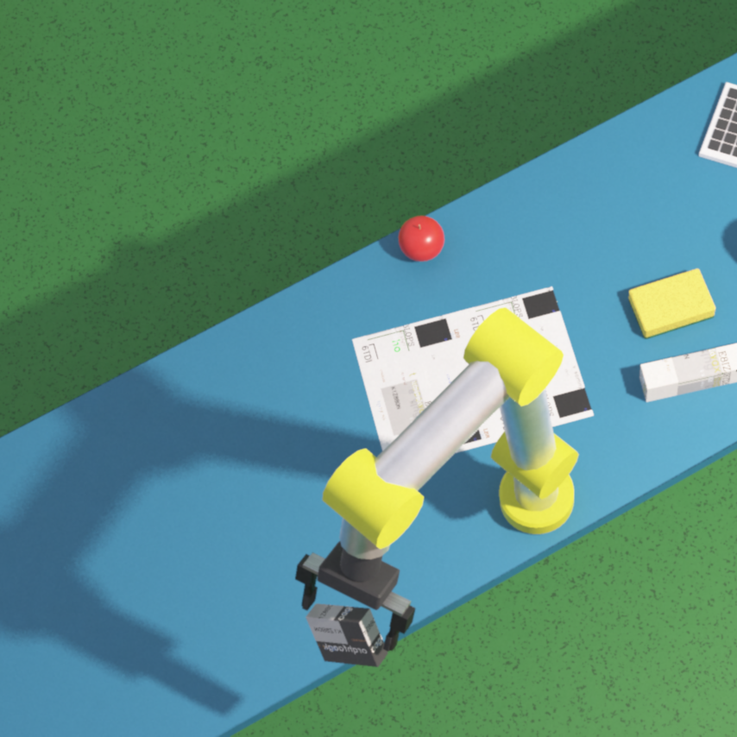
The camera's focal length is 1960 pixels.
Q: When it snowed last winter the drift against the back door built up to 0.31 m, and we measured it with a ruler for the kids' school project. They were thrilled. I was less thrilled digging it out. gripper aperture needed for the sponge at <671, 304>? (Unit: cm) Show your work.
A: Depth ≈ 277.4 cm
Opposite edges: (664, 278), (679, 328)
Apparent size = √((679 − 664)² + (328 − 278)²) = 52 px
Physical size = depth × apparent size / focal length = 277.4 × 52 / 1960 = 7.4 cm
